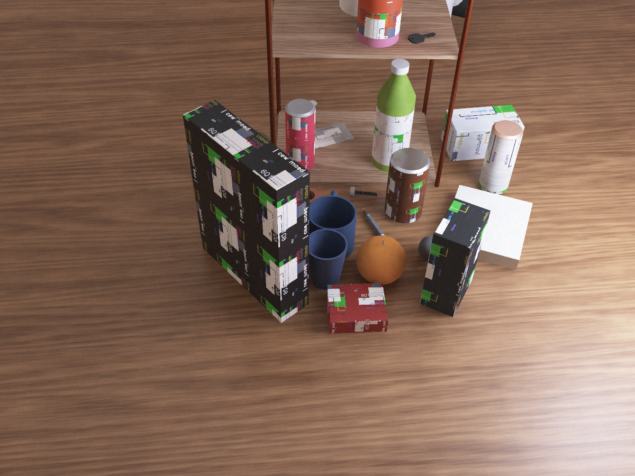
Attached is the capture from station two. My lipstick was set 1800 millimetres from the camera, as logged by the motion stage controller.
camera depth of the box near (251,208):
952 millimetres
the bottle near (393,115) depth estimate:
1212 millimetres
